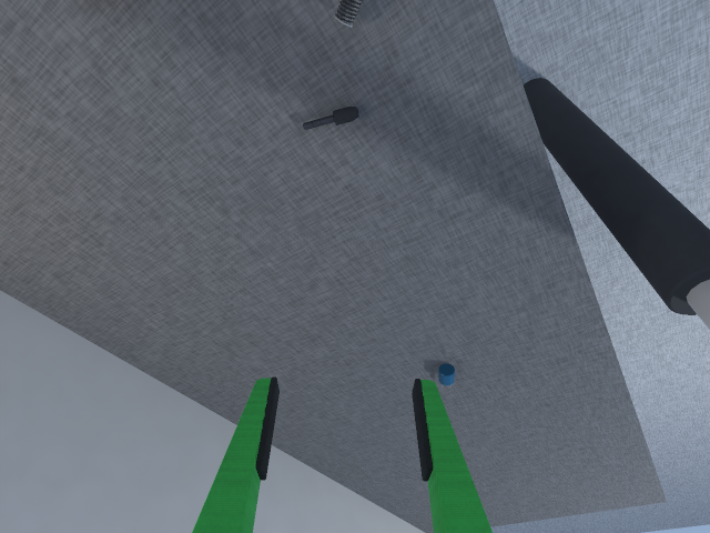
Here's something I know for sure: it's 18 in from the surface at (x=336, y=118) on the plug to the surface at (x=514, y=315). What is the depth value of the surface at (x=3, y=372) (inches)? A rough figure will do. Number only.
25
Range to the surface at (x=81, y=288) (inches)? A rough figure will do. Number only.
26
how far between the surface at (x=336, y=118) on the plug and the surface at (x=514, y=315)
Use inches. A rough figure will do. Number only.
18
